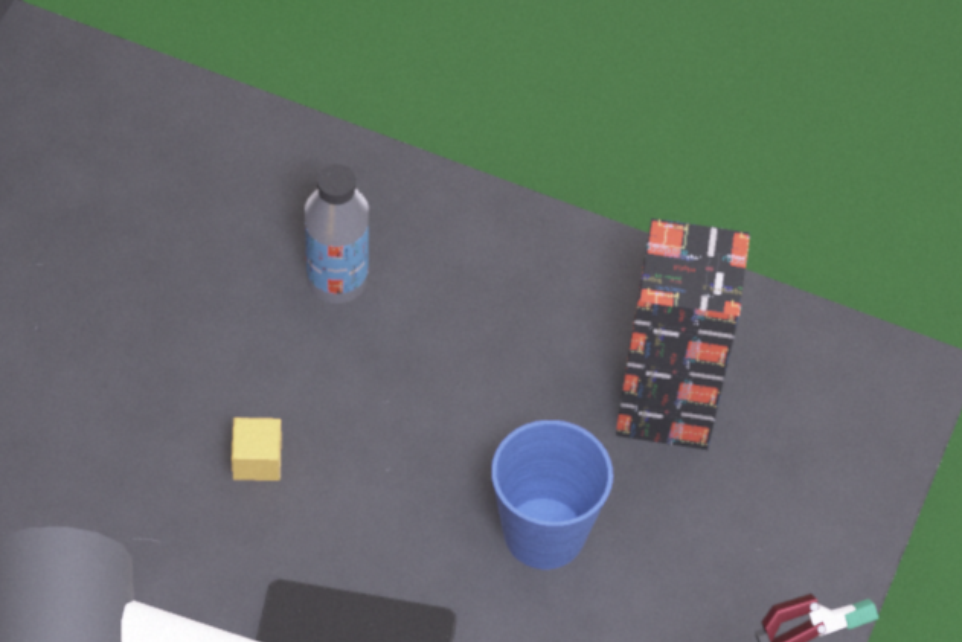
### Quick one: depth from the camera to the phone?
2.07 m

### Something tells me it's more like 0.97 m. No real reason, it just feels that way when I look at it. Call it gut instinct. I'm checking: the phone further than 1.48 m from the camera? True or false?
true

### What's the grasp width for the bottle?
0.05 m

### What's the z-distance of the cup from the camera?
2.12 m

